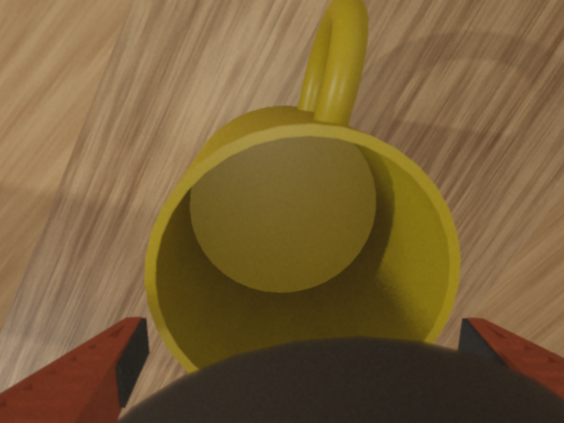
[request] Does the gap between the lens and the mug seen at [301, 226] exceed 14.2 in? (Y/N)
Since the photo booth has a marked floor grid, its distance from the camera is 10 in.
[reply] N
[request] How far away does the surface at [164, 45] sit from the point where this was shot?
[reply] 8.8 in
